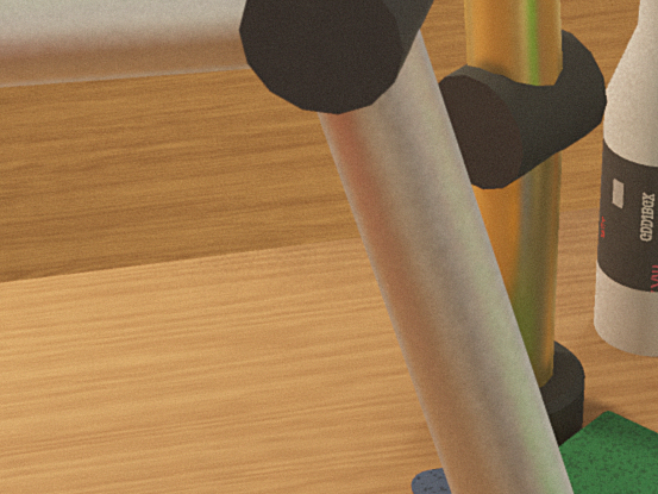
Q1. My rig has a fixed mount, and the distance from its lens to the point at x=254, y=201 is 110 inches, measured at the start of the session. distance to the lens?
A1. 110 inches

